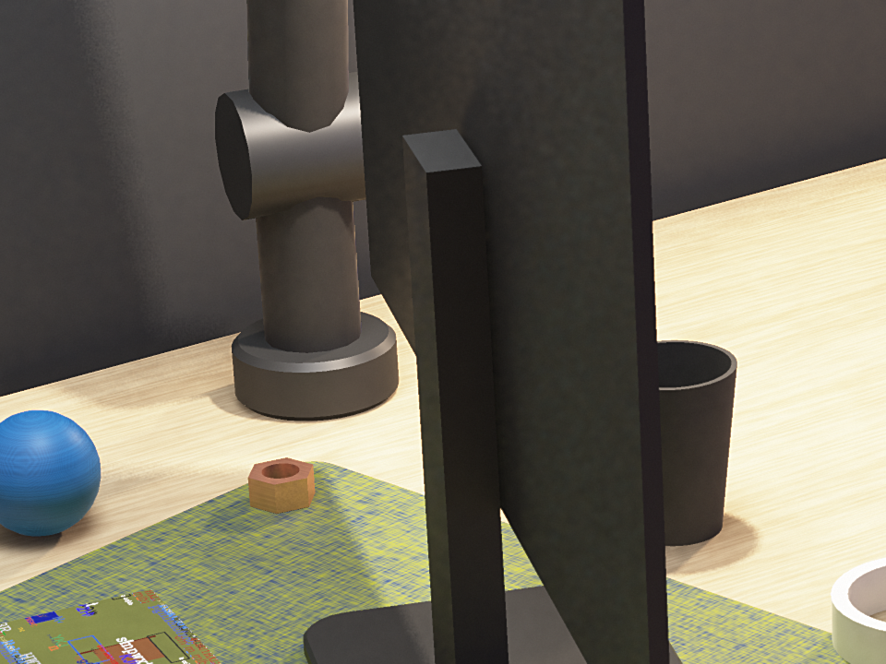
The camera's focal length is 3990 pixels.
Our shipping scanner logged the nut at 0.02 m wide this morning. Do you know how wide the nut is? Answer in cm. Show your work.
Real size ≈ 2.0 cm (given)
Answer: 2.0 cm
